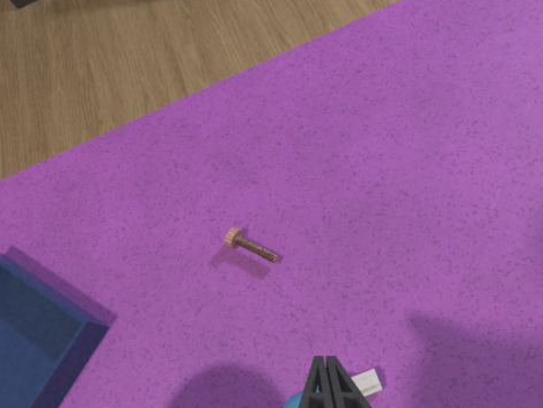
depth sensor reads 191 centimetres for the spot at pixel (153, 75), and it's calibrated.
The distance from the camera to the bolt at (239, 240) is 39 centimetres.
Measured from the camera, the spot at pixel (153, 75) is 191 centimetres away.
